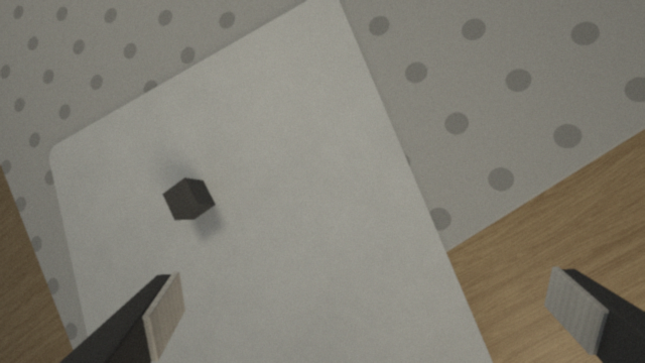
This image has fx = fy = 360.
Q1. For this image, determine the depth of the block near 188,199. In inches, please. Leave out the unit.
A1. 13.5

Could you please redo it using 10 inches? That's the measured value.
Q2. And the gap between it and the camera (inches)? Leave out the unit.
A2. 10

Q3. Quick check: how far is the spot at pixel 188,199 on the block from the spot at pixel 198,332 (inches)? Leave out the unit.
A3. 3.9

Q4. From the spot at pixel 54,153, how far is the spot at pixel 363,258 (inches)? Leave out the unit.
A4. 11.5

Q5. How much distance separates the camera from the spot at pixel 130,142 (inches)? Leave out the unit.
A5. 11.9

